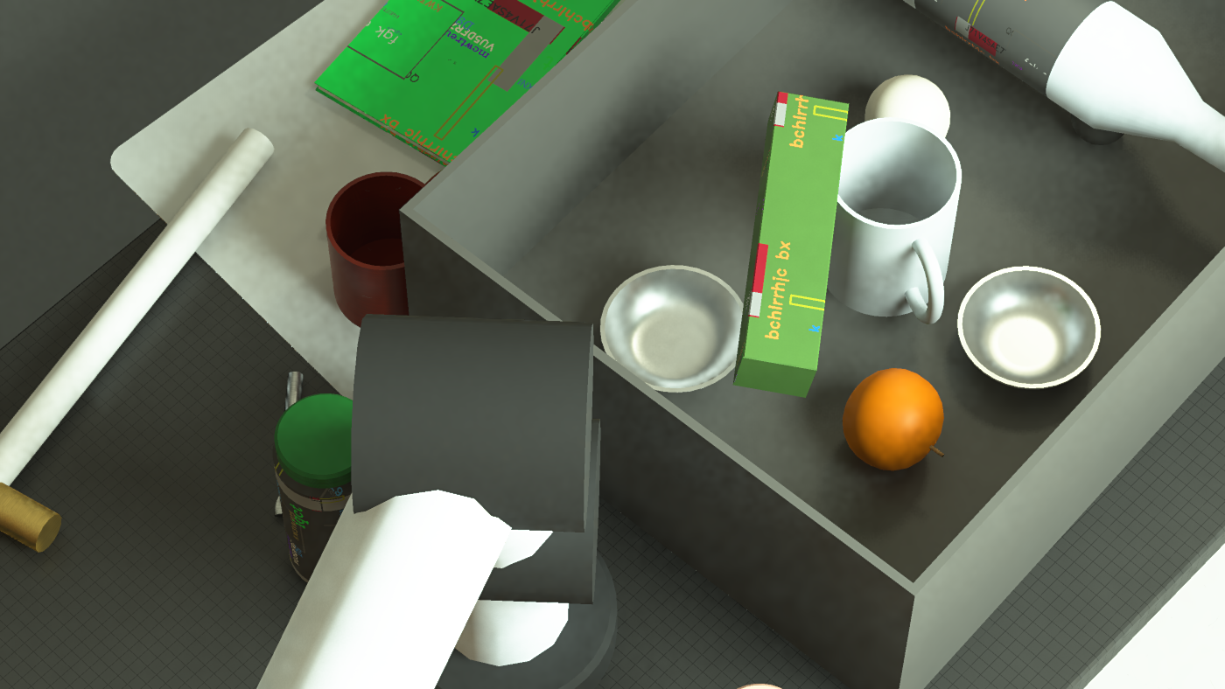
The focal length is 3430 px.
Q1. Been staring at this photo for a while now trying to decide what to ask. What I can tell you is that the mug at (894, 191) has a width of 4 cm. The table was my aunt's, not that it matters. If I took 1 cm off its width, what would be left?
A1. 3 cm.

